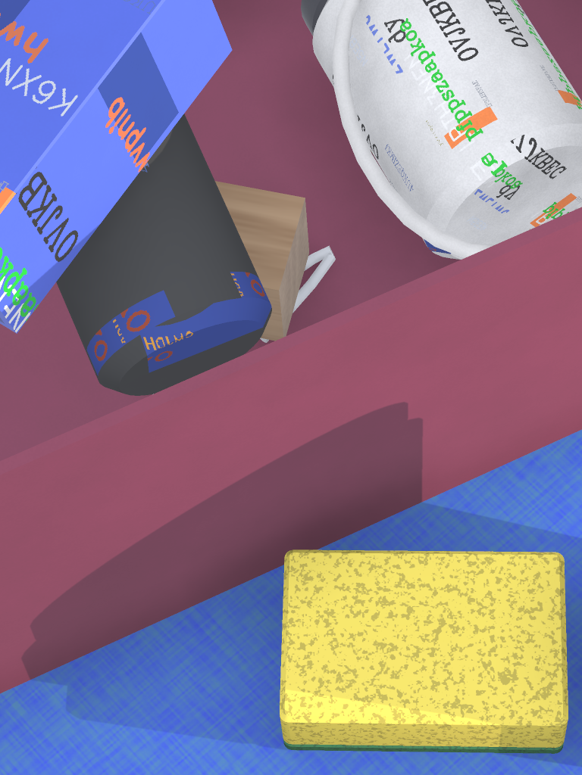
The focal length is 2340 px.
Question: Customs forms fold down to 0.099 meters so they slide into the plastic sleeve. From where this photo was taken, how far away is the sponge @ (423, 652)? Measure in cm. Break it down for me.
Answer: True span ≈ 10.3 cm
Edge pixels: (281, 650), (566, 652)
Span in the image = √((566 − 281)² + (652 − 650)²) = 285 px
Depth = focal length × true span ÷ span in the image = 2340 × 10.3 ÷ 285 = 84.6 cm
